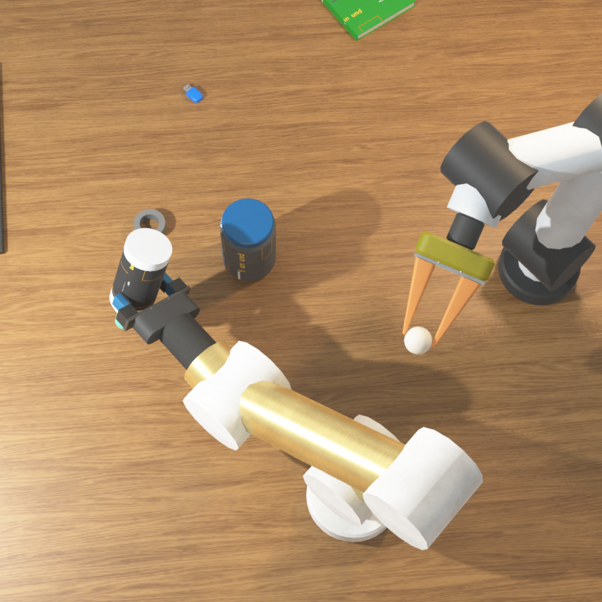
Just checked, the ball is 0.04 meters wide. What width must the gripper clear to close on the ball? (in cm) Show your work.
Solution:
True span = 4.0 cm (given)
Answer: 4.0 cm
